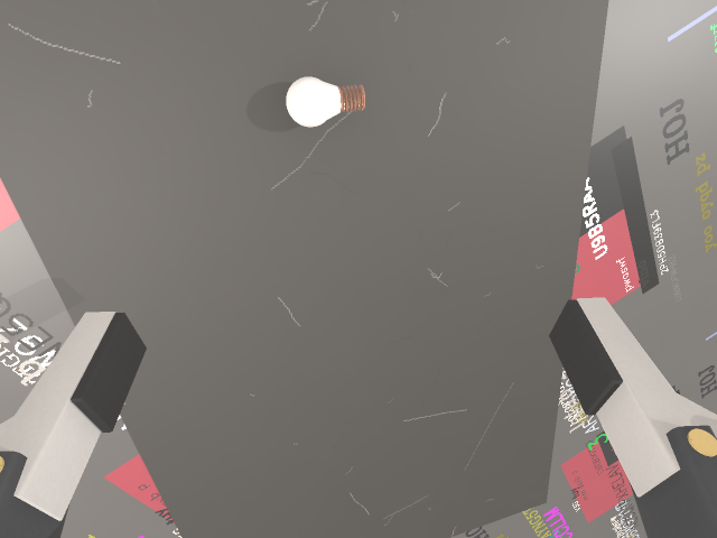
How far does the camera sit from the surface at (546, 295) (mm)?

289

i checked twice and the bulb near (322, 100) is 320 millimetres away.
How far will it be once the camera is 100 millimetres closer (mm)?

220

